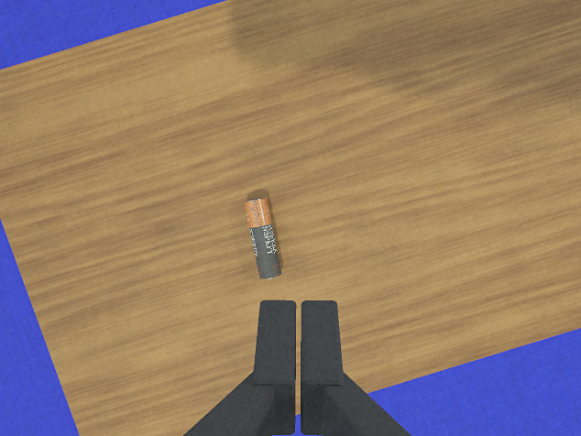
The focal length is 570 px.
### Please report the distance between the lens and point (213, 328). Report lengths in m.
0.371 meters

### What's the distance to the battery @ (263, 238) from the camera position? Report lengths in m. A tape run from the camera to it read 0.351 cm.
Roughly 0.351 meters. The 0.351 cm figure must have the wrong number or unit.

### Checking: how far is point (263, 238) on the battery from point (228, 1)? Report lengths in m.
0.148 meters

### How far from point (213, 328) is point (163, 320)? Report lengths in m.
0.033 meters

